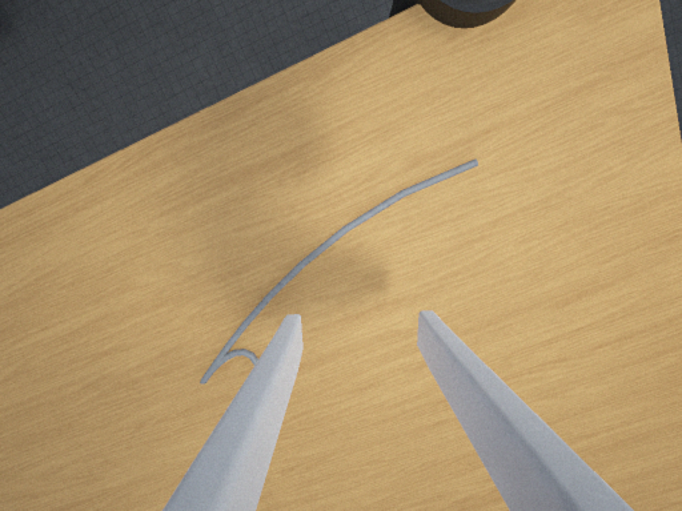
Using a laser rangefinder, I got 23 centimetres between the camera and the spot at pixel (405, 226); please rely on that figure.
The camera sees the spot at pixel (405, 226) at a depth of 23 centimetres.
